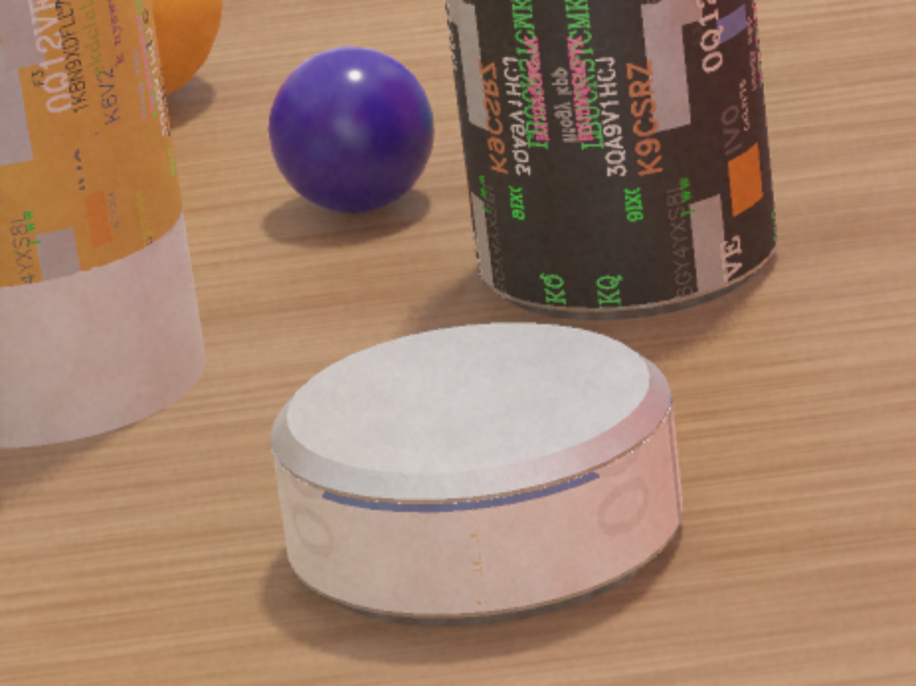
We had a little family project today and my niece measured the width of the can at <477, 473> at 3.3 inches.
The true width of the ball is 1.7 inches.
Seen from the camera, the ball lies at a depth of 42.3 inches.
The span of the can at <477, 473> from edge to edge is 3.3 inches.
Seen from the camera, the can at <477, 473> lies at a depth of 33.8 inches.
